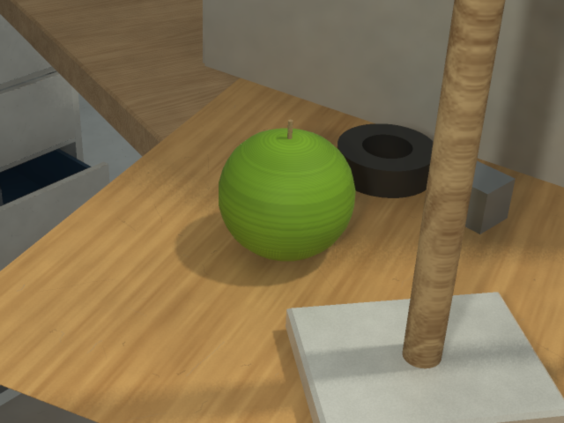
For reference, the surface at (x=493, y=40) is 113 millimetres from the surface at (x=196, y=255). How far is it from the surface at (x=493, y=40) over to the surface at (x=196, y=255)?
113 millimetres
